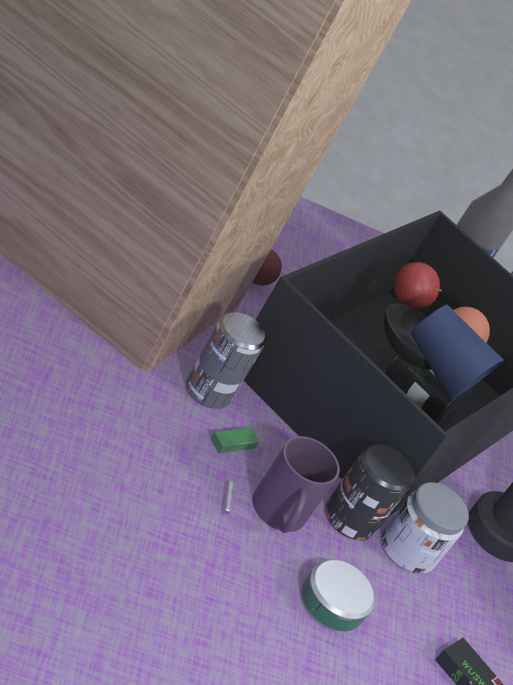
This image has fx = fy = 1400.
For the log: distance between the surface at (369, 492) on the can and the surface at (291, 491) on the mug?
0.1 meters
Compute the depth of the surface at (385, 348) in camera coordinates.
2.09 meters
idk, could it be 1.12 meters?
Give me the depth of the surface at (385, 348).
2.09 meters
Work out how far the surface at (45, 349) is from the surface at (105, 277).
0.12 meters
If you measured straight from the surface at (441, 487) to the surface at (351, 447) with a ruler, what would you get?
0.13 meters
